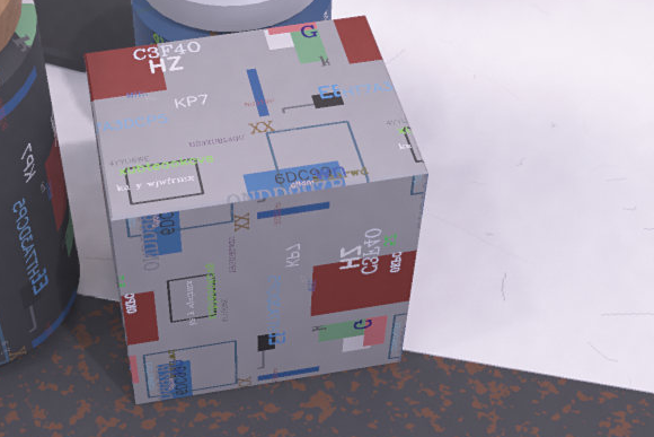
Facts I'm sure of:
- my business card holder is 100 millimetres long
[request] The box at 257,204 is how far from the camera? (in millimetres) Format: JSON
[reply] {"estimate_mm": 367}
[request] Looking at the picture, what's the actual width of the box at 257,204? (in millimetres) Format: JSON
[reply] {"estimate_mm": 96}
